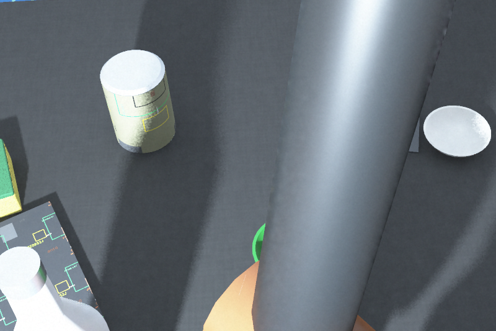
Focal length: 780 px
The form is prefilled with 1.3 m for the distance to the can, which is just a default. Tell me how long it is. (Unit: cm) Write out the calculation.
Depth ≈ 92.4 cm
Edges: (127, 50), (152, 151)
Apparent size = sqrt((152 - 127)^2 + (151 - 50)^2) = 104 px
Actual size = depth * apparent size / focal length = 92.4 * 104 / 780 = 12.3 cm
